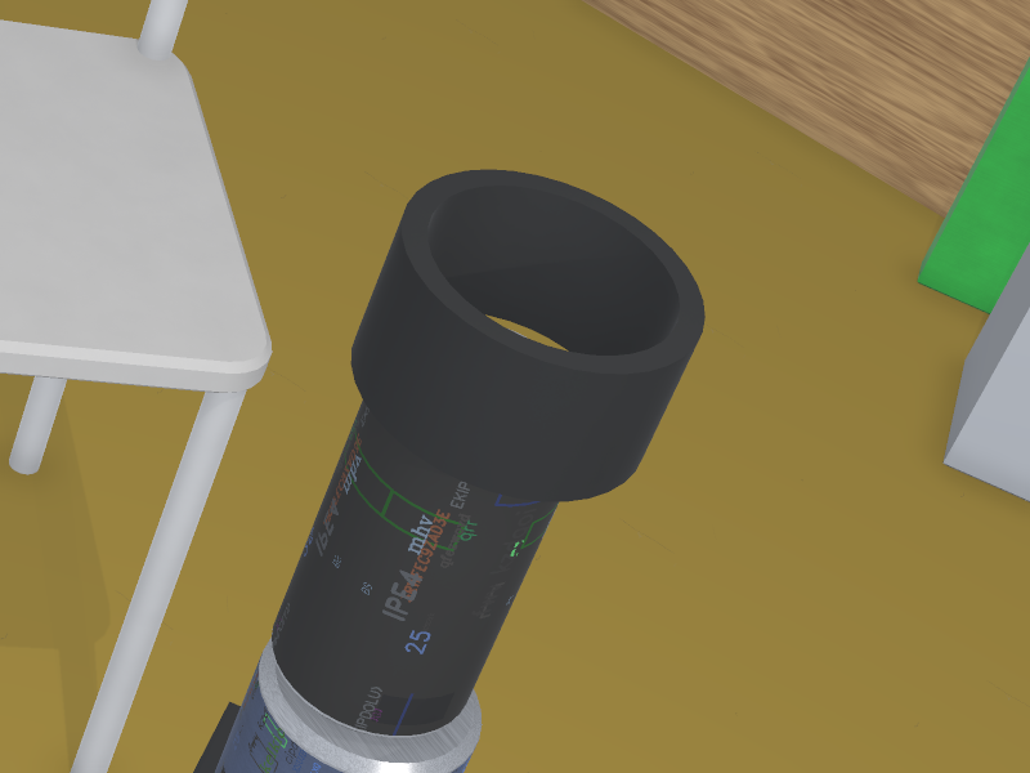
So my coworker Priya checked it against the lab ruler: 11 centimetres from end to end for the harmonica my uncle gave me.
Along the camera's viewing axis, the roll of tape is 81 centimetres out.
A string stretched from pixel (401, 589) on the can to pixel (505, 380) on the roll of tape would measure 10 centimetres.
